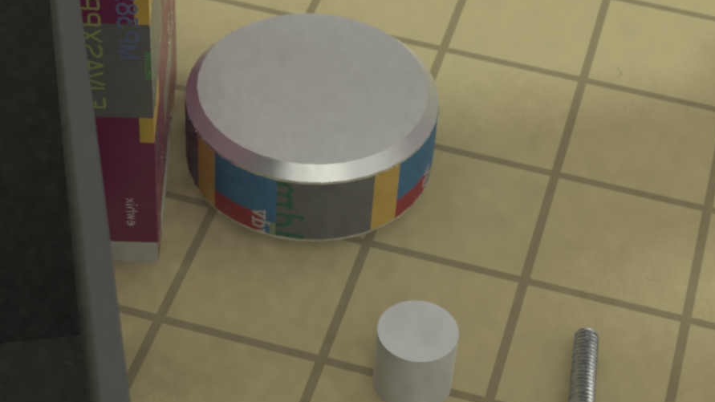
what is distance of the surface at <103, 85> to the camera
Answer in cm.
around 50.2 cm

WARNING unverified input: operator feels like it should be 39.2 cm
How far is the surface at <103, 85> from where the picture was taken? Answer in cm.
around 50.2 cm

